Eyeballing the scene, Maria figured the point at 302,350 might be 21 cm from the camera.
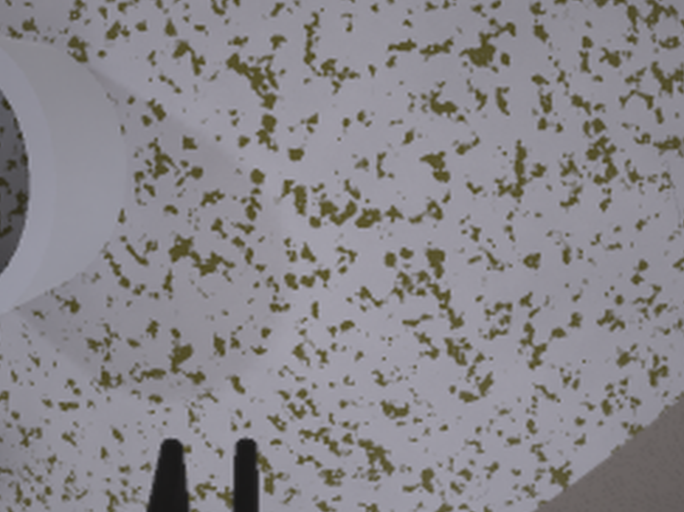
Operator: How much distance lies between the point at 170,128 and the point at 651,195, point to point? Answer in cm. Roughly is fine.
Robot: 16
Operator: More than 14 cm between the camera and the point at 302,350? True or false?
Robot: True.
